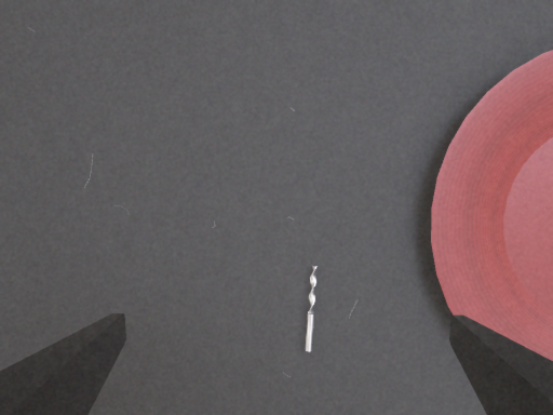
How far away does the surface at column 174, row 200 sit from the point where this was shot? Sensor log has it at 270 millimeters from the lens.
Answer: 270 millimeters.
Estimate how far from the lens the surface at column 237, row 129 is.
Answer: Approx. 269 millimeters.
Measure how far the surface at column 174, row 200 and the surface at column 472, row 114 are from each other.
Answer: Approx. 160 millimeters.
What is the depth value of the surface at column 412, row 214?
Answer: Approx. 266 millimeters.
